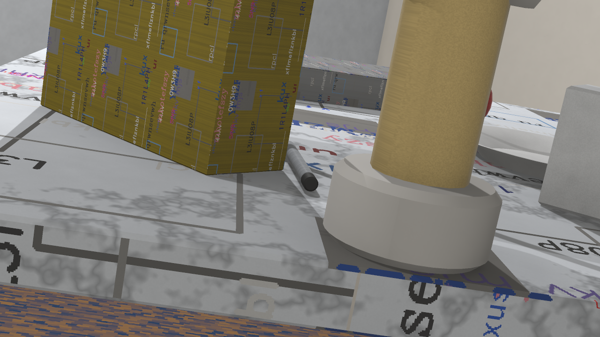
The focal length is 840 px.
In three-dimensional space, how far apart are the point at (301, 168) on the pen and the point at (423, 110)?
~0.136 m
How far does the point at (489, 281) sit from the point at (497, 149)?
~0.361 m
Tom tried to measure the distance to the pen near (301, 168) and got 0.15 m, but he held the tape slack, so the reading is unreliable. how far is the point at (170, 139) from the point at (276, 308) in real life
~0.156 m
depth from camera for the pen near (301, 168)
~0.479 m
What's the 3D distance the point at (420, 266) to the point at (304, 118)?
~0.367 m
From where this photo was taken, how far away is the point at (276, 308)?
~0.349 m
